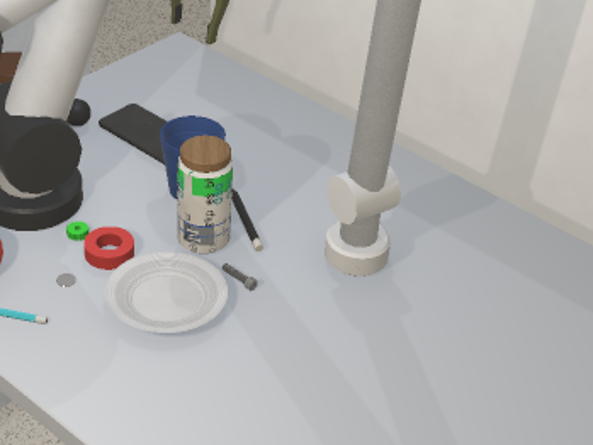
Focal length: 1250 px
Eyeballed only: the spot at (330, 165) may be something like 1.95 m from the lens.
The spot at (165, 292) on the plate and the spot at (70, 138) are 0.23 m apart.
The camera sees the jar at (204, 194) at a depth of 1.5 m.
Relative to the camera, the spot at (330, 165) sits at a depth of 1.73 m.
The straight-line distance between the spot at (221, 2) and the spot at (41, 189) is 0.37 m.
